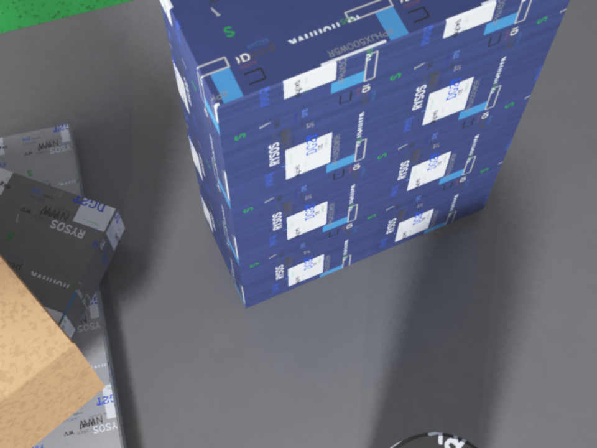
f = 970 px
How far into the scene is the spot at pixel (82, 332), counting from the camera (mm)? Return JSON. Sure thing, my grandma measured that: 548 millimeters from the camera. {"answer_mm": 548}
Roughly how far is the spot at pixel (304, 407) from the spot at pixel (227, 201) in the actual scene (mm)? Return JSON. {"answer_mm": 158}
